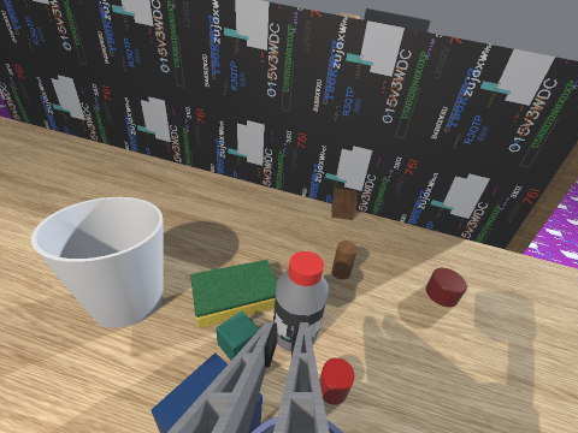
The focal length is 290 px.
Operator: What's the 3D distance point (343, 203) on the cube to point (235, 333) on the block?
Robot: about 0.272 m
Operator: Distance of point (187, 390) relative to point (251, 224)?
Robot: about 0.265 m
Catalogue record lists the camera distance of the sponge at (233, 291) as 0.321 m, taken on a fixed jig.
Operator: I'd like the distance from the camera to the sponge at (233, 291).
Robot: 0.321 m
